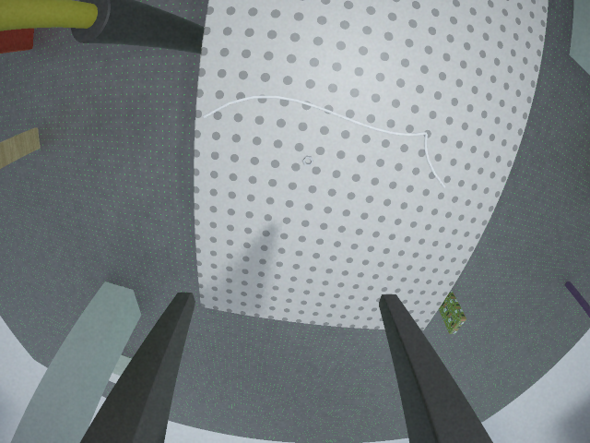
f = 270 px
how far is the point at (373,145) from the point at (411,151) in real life 6 centimetres
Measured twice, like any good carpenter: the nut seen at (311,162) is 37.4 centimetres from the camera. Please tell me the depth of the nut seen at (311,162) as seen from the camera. 37.4 centimetres
